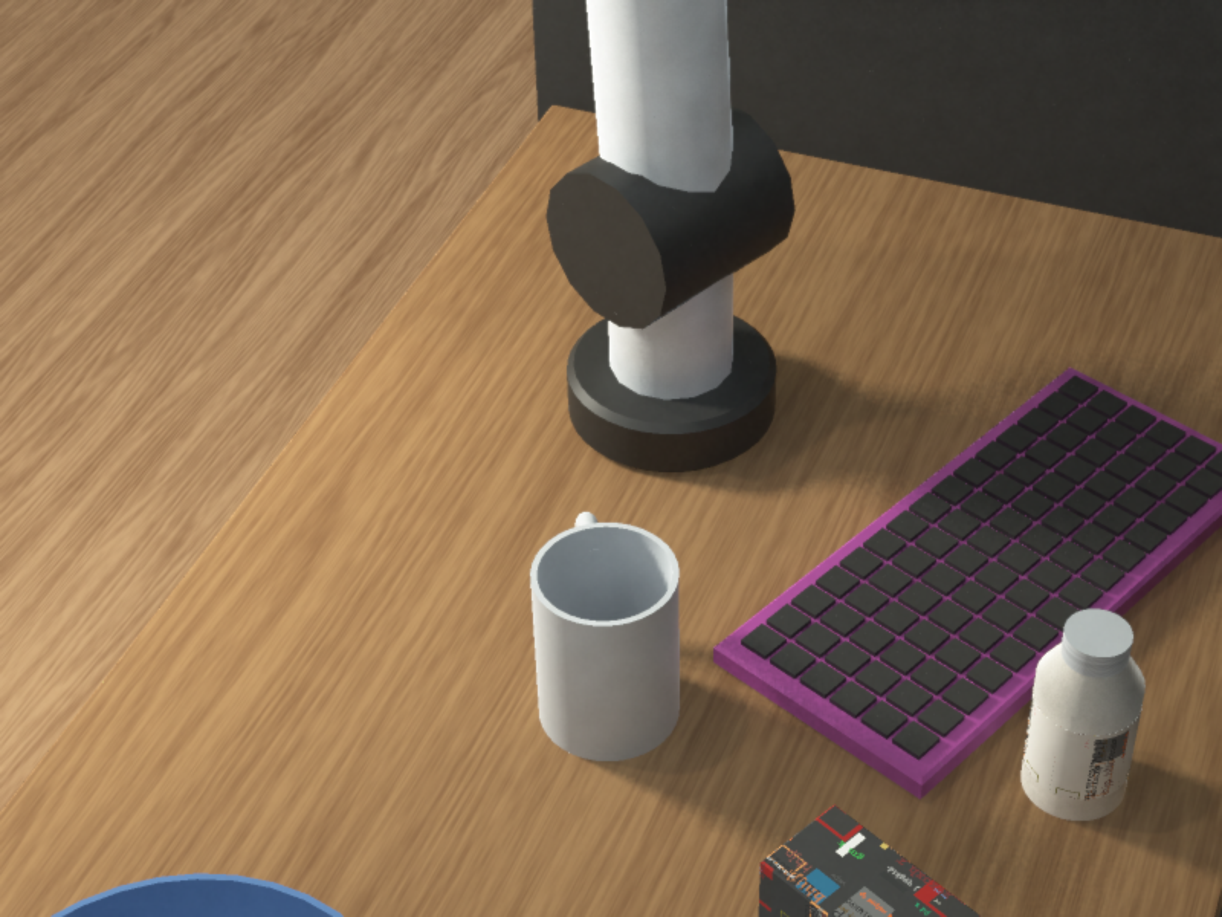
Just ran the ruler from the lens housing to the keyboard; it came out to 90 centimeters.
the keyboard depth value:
90 centimeters
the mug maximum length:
9 centimeters
